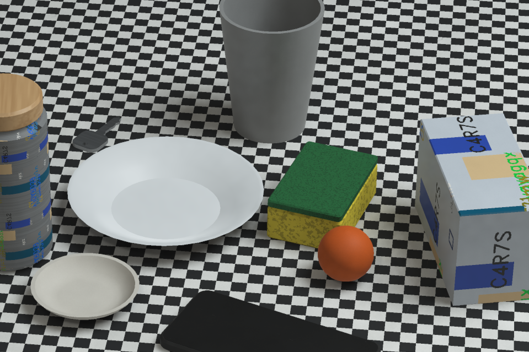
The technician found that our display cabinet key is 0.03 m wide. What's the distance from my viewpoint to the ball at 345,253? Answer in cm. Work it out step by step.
True span: about 3.9 cm
Edges: (318, 253), (373, 253)
Span in pixels = 373 - 318 = 55 px
Focal length: about 2280 px
Distance = focal length * true span / span in pixels = 2280 * 3.9 / 55 = 161.7 cm
